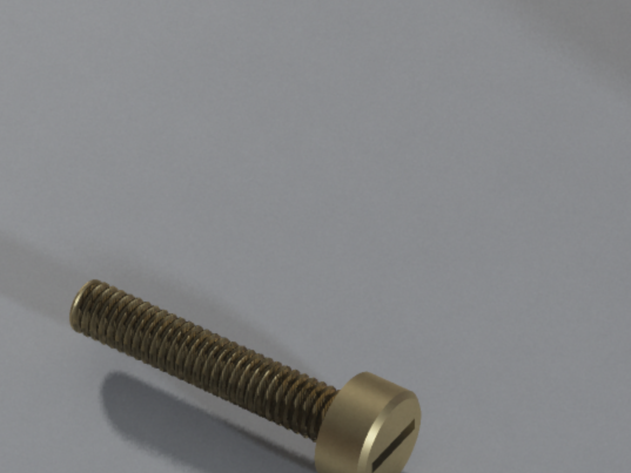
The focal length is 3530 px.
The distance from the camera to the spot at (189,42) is 21.4 inches.
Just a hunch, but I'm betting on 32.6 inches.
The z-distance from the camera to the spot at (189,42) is 21.4 inches.
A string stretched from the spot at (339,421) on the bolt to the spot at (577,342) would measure 1.9 inches.
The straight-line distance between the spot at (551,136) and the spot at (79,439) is 3.7 inches.
